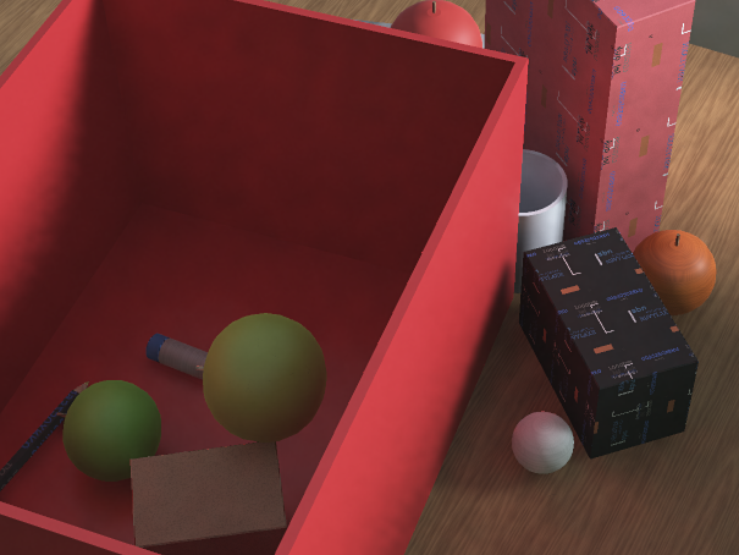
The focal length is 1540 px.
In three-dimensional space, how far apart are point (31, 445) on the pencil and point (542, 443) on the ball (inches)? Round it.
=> Around 13 inches, point to point.
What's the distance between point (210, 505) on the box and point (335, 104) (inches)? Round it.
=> It's about 11 inches.
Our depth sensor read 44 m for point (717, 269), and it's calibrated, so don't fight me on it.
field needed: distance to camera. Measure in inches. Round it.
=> Roughly 44 inches. The 44 m figure must have the wrong number or unit.
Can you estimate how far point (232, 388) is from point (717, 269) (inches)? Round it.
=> Roughly 16 inches.
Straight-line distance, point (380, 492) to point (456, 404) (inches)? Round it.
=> About 6 inches, straight-line.
